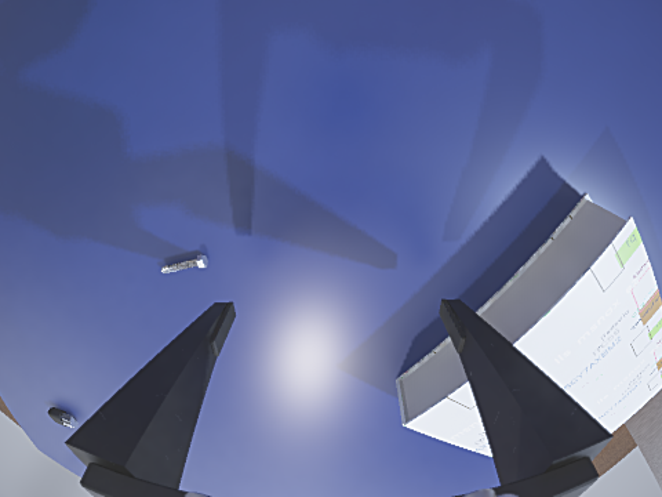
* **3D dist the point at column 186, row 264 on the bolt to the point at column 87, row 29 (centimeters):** 10.8
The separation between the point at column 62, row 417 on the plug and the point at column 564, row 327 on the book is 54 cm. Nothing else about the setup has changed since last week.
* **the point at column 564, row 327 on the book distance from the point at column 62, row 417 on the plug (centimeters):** 54
